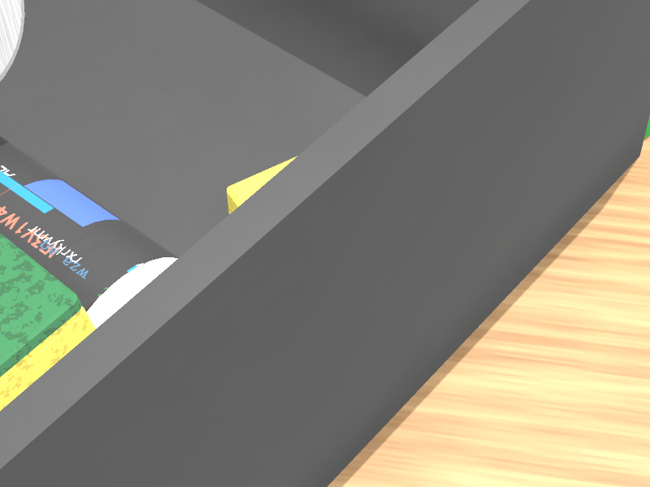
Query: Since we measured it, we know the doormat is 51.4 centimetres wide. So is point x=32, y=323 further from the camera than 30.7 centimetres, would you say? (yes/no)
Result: Yes
